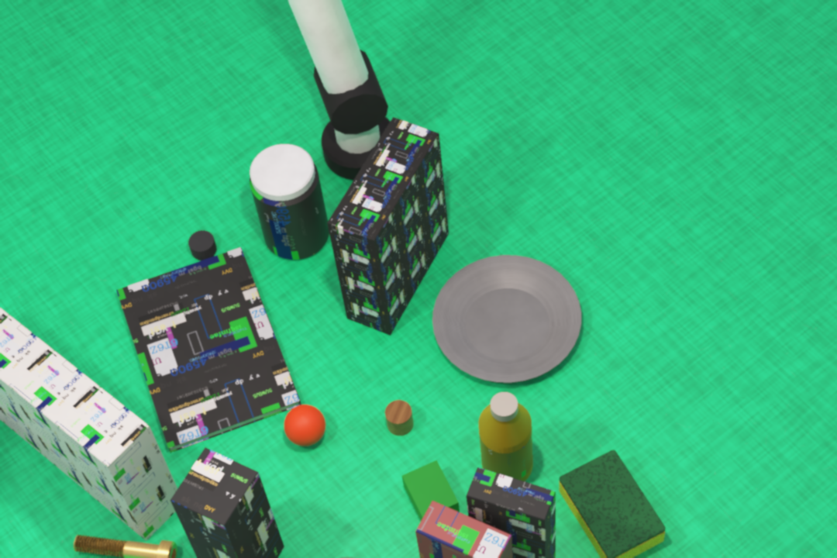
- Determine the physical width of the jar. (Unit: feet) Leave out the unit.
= 0.3
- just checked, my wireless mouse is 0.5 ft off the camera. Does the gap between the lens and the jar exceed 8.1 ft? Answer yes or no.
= no
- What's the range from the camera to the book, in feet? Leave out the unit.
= 6.5
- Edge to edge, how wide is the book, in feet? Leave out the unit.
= 0.5
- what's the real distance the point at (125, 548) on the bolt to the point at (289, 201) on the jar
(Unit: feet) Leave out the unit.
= 1.5
